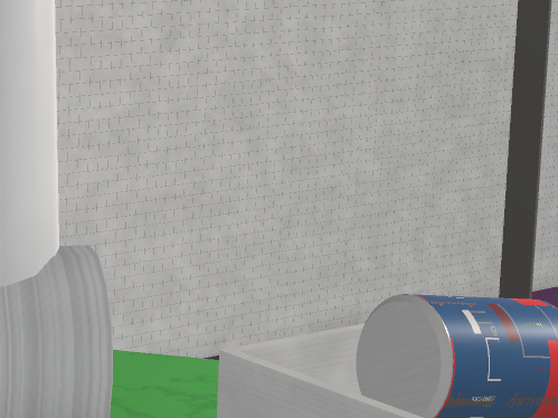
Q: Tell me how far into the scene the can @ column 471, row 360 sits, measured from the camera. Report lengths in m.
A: 1.117 m
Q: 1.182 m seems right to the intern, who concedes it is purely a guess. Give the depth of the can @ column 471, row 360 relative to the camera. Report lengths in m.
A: 1.117 m
